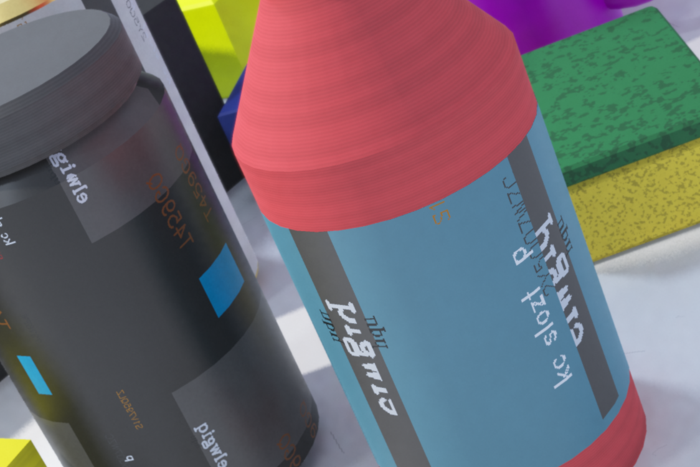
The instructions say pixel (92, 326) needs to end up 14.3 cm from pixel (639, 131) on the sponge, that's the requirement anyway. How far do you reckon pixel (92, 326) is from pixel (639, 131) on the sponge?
It's about 16.1 cm.
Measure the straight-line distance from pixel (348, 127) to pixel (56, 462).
Straight line: 19.1 cm.
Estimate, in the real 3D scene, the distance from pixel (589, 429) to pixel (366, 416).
They're about 4.9 cm apart.
